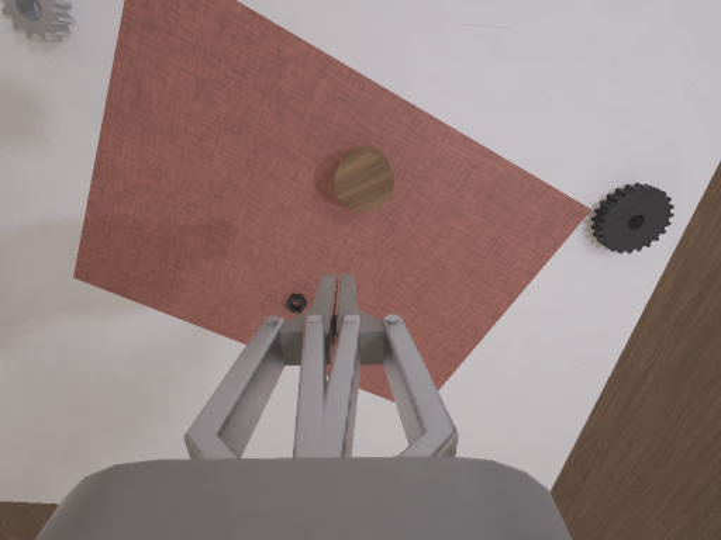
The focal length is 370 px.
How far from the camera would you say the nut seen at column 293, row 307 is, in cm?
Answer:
35
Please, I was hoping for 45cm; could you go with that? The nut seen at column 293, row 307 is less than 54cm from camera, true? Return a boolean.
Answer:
true
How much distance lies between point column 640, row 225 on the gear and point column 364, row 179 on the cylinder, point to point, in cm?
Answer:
23
